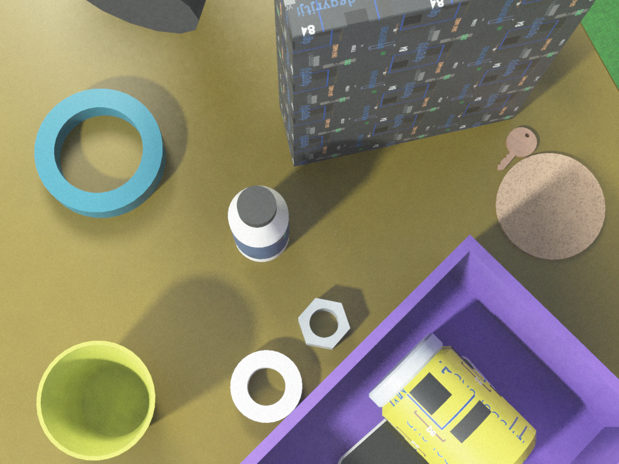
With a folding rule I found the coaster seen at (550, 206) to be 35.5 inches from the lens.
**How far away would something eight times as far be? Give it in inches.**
It works out to 284 inches.

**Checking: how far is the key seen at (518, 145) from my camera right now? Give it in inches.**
It's 35.9 inches away.

